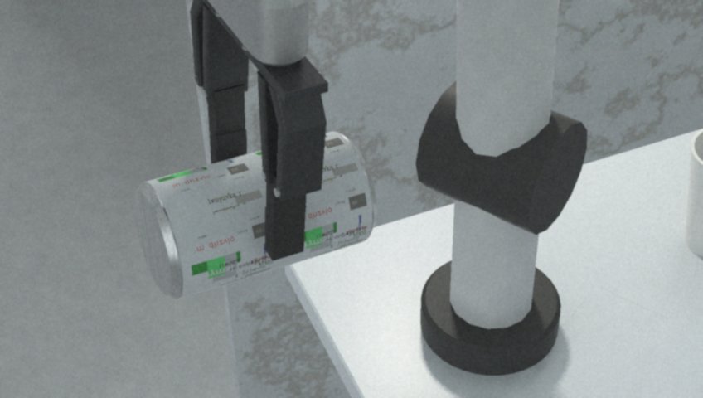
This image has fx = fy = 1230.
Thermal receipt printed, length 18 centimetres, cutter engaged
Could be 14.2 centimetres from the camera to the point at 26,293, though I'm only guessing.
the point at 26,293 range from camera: 233.2 centimetres
